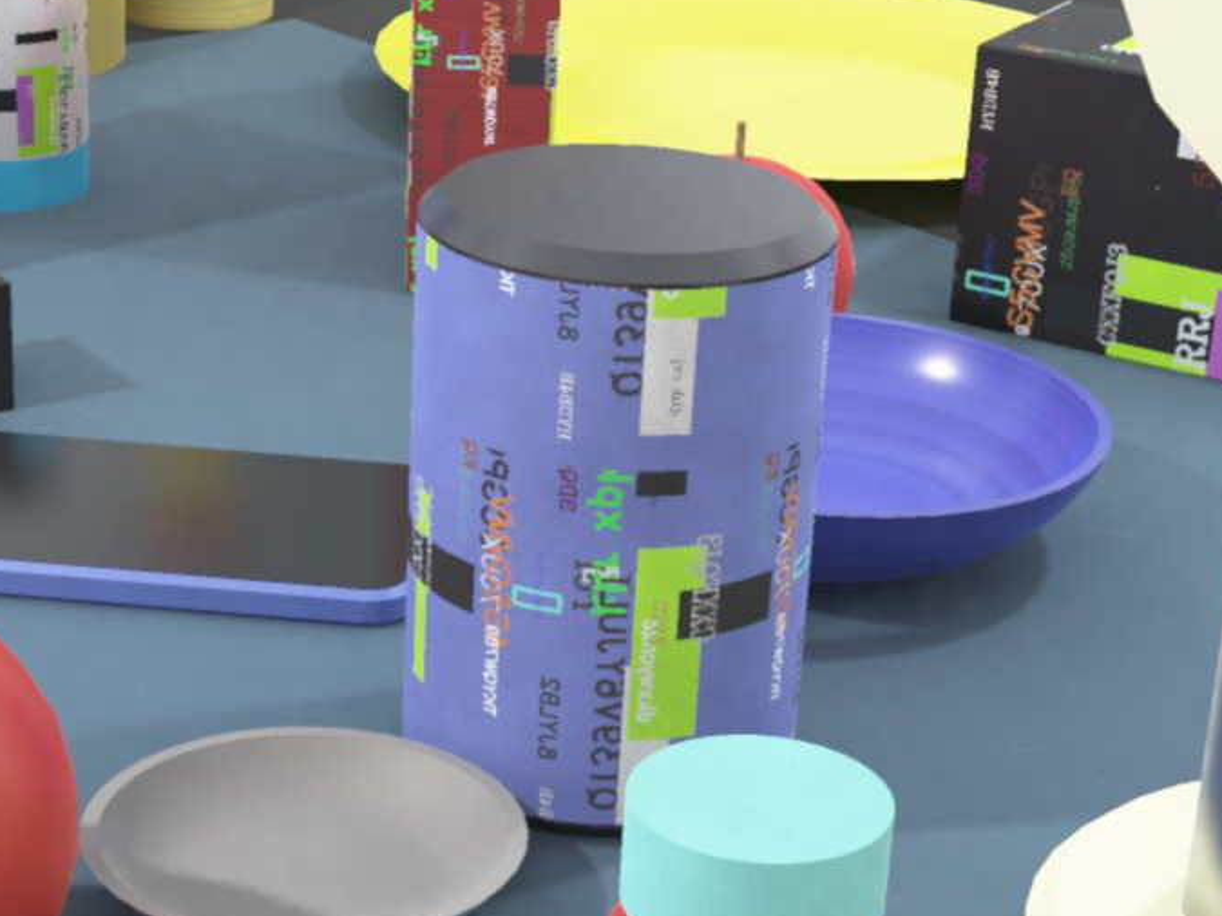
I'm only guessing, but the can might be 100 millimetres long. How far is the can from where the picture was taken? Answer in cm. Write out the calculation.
Real size ≈ 12.7 cm
Endpoints: (608, 837), (629, 143)
Size in the image = sqrt((629 - 608)^2 + (837 - 143)^2) = 694 px
Focal length ≈ 2970 px
Depth = focal length * real size / size in the image = 2970 * 12.7 / 694 = 54.4 cm
